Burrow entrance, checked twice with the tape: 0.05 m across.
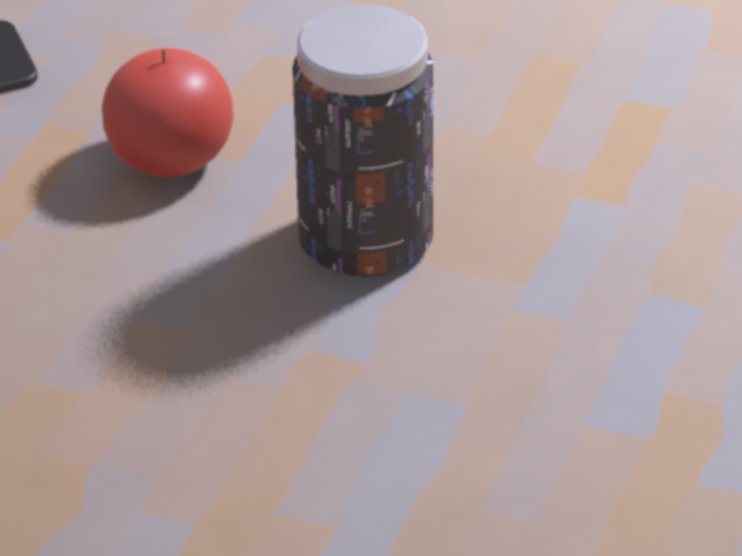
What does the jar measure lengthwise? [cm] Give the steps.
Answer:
Depth ~ 153.7 cm
Opposite edges: (362, 5), (362, 275)
Apparent size = 275 - 5 = 270 px
Focal length ~ 2630 px
Real size = depth * apparent size / focal length = 153.7 * 270 / 2630 = 15.8 cm
